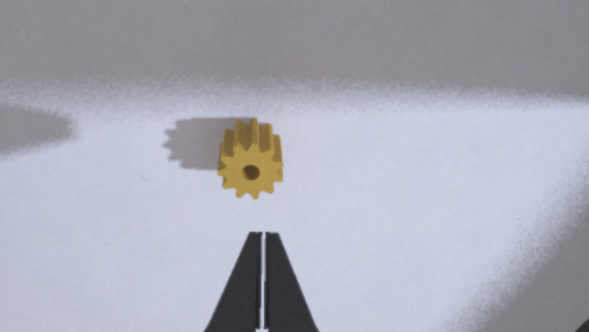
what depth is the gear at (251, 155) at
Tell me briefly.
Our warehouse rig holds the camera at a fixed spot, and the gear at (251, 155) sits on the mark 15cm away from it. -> You said it's 15cm.
